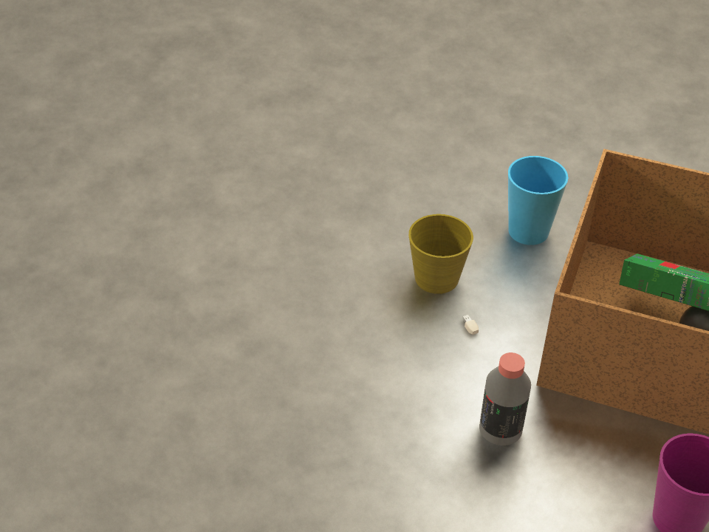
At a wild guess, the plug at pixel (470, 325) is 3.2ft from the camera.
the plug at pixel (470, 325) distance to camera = 5.2ft
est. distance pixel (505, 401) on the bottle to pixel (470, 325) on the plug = 0.7ft
